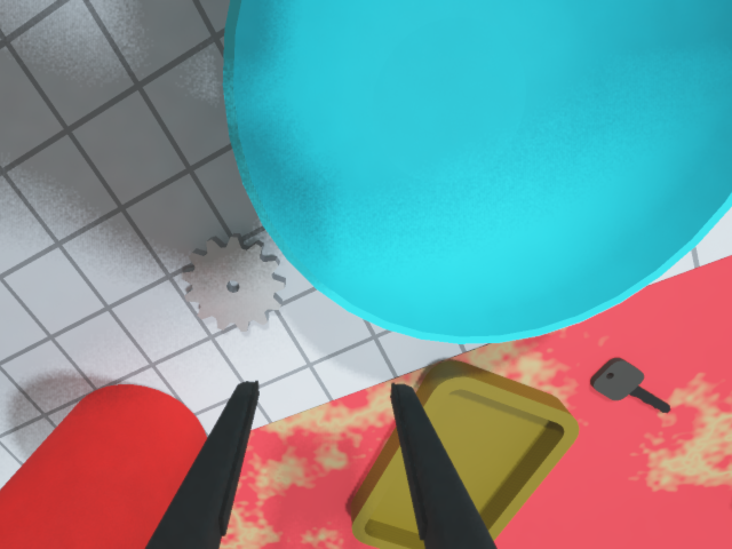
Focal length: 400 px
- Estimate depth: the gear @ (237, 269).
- 18.8 cm.
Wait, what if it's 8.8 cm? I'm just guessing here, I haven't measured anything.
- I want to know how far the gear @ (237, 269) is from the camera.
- 18.8 cm.
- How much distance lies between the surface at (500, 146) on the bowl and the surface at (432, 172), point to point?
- 3 cm.
